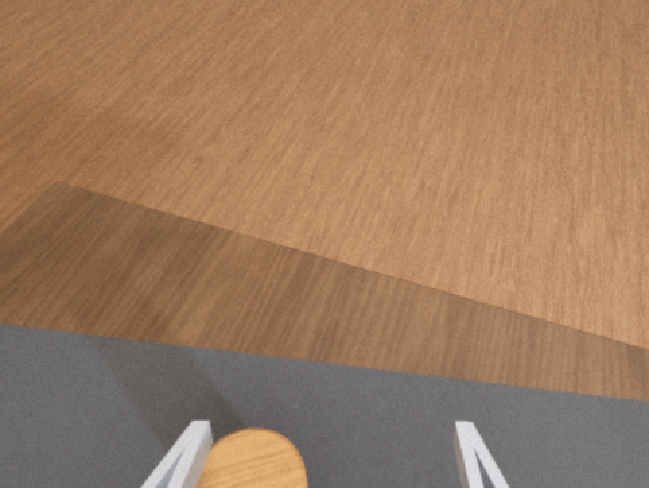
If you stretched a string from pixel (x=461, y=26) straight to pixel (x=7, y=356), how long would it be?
Approx. 88.8 inches.
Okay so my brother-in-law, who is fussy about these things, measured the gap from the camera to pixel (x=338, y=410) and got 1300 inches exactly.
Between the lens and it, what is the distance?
1300 inches can't be right. It looks like about 9.1 inches.
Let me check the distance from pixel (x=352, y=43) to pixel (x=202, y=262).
Approx. 75.6 inches.
